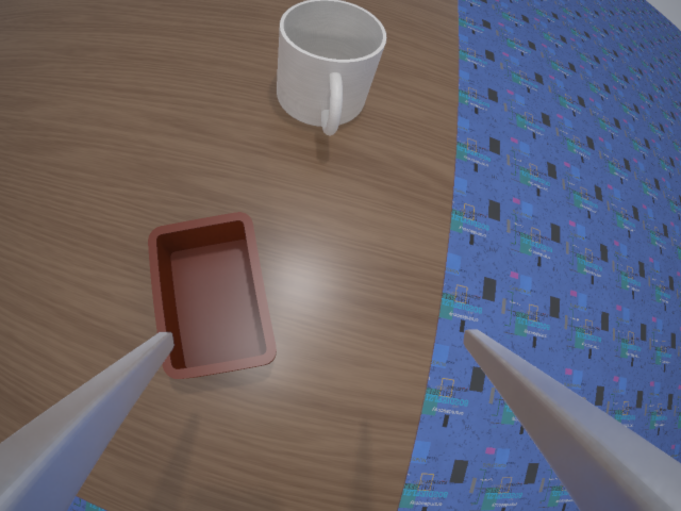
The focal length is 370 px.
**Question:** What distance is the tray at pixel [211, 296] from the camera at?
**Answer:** 274 millimetres

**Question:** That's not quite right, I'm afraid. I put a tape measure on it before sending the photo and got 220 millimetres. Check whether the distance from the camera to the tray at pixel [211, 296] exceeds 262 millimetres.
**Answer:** no

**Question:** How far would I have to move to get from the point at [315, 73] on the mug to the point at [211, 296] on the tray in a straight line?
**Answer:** 157 millimetres

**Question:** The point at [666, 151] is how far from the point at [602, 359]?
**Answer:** 1194 millimetres

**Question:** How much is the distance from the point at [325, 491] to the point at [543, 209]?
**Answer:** 992 millimetres

